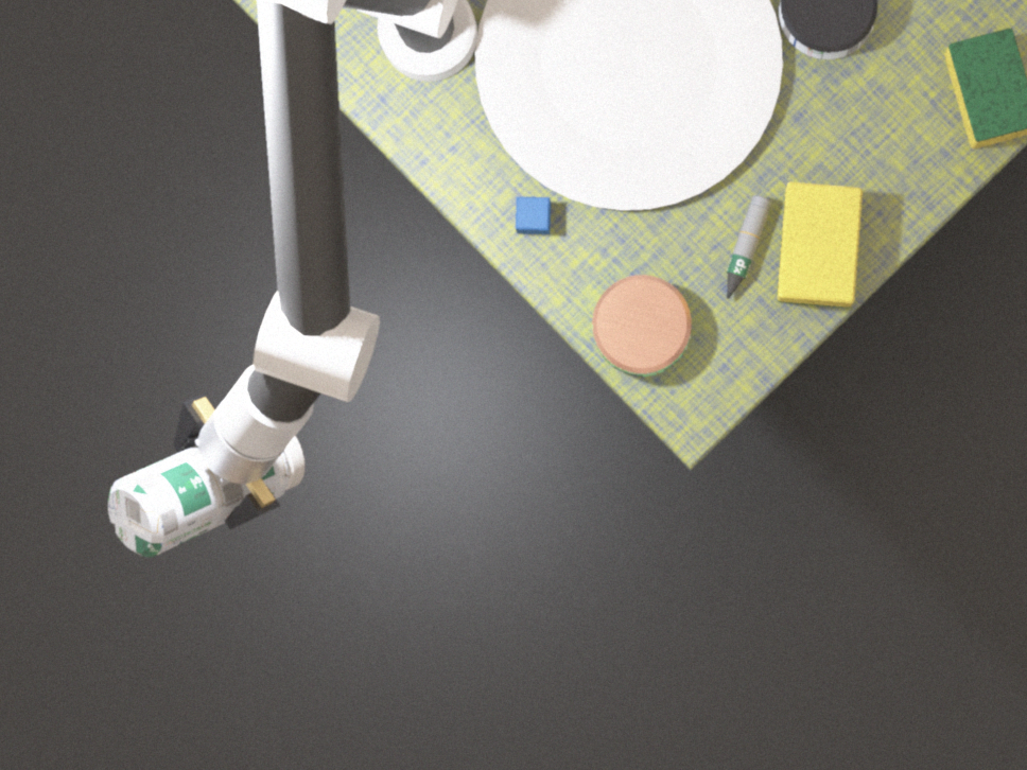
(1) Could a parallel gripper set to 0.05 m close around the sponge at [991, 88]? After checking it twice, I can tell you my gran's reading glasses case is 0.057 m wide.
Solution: No.
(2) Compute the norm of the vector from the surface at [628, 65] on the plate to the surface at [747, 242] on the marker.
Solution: Approximately 0.19 m.
